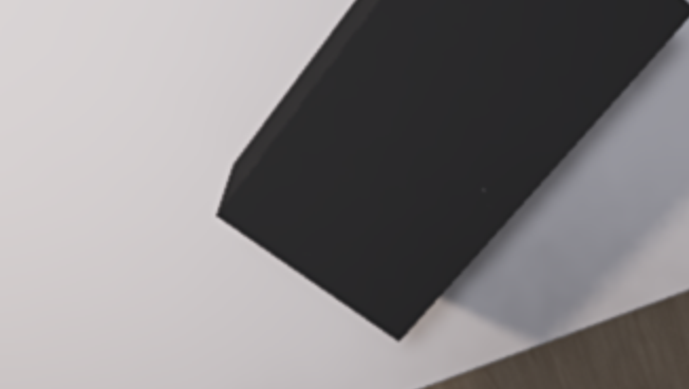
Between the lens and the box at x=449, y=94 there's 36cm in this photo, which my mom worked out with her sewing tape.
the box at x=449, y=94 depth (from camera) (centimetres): 36
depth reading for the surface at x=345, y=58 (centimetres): 35.4
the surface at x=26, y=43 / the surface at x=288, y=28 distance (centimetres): 13
